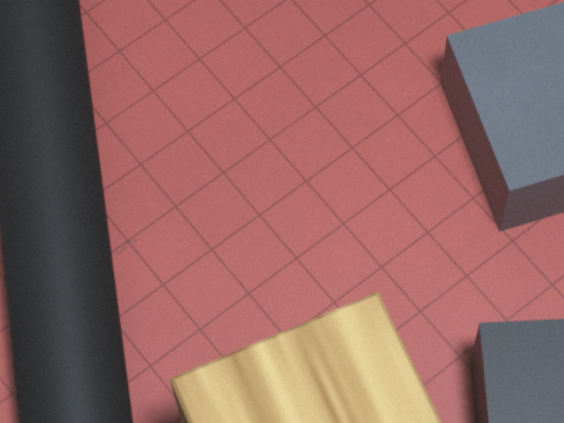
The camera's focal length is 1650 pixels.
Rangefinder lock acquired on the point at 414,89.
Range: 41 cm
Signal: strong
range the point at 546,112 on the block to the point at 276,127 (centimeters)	7
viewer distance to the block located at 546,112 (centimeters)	38
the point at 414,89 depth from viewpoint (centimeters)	41
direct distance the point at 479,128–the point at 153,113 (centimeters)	8
